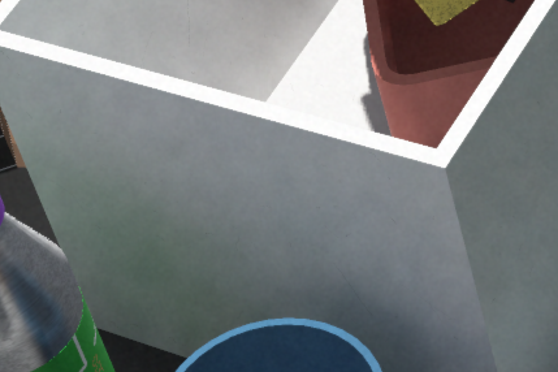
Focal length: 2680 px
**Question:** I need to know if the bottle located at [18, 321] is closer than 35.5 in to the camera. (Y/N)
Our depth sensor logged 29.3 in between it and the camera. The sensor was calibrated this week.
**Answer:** Y.

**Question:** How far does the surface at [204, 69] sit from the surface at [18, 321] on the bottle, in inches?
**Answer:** Approximately 6.4 in.

